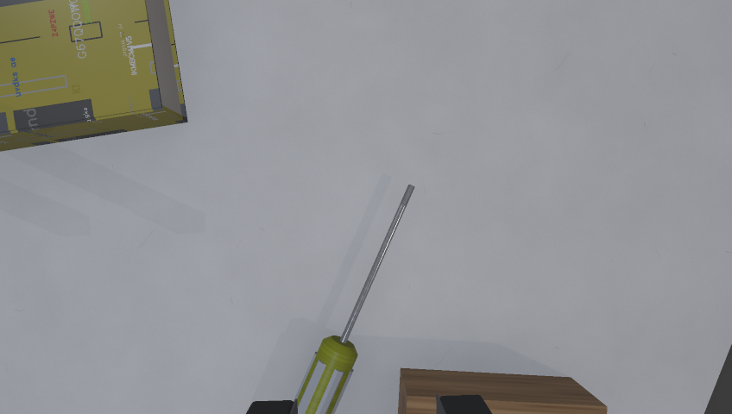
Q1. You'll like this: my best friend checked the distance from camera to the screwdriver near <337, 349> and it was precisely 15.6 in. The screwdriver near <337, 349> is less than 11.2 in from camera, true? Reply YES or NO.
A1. NO.

